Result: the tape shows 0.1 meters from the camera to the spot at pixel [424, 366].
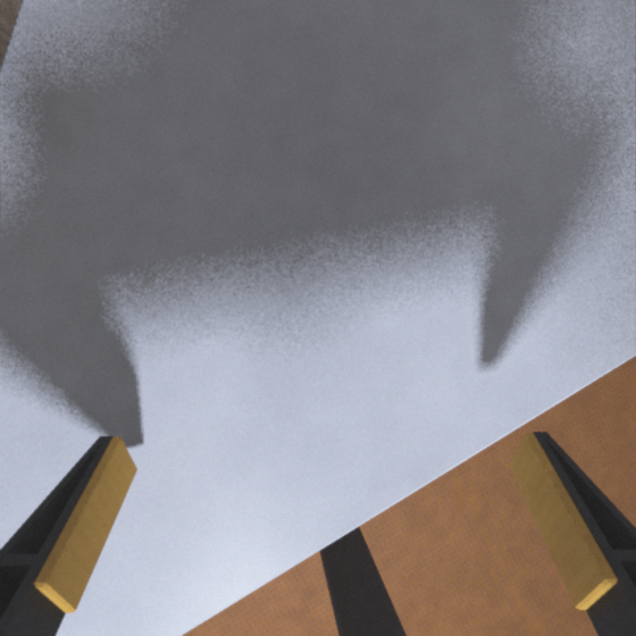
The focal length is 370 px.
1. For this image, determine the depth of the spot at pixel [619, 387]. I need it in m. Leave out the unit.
0.833
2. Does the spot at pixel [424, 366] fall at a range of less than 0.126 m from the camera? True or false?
True
